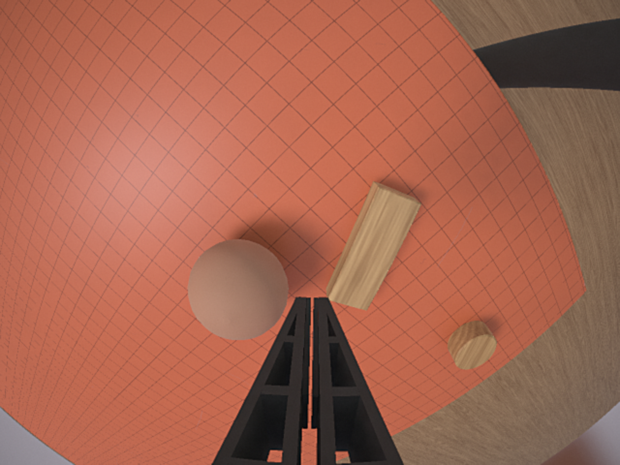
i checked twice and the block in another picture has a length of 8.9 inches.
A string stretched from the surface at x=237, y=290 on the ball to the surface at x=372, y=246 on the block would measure 3.7 inches.
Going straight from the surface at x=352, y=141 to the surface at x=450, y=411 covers 75 inches.
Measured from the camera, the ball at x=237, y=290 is 6.5 inches away.
